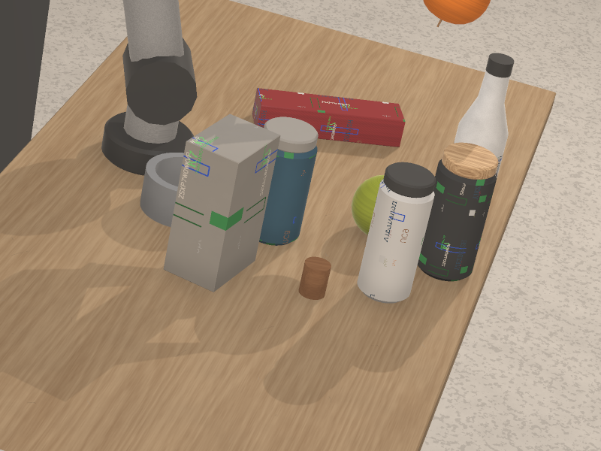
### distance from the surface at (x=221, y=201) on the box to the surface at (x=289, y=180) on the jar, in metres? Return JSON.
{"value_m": 0.14}

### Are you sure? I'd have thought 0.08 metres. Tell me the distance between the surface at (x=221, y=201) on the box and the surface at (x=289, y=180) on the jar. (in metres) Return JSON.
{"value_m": 0.14}

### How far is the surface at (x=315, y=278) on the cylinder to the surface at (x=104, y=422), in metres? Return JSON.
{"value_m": 0.36}

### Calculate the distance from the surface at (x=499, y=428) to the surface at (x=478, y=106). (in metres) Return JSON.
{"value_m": 0.99}

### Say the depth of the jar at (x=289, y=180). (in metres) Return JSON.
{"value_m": 2.32}

